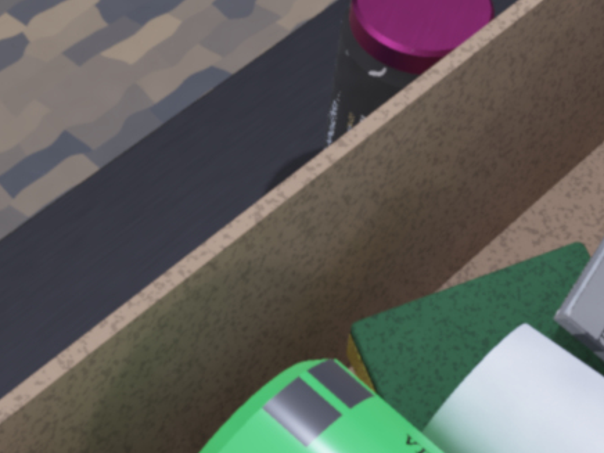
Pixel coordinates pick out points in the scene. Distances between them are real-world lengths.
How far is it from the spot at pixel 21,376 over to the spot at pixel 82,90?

around 106.5 cm

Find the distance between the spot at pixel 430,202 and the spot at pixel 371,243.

around 3.9 cm

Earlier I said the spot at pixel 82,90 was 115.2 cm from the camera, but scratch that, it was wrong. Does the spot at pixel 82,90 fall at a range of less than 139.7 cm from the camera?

no

